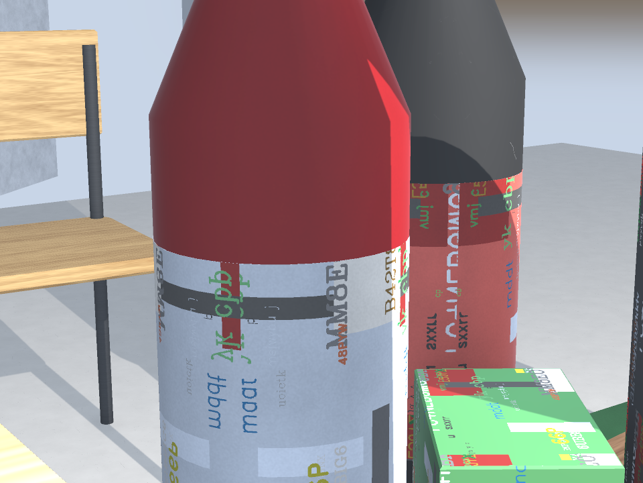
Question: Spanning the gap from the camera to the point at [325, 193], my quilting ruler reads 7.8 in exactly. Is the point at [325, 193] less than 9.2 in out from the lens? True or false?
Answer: true

